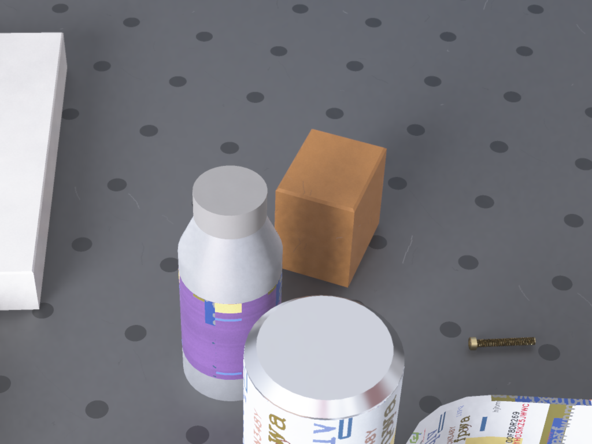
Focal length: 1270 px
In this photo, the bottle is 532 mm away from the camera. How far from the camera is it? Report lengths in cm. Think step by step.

Distance from the camera ≈ 53.2 cm, as given
There's nothing to calculate: the depth is 53.2 cm.
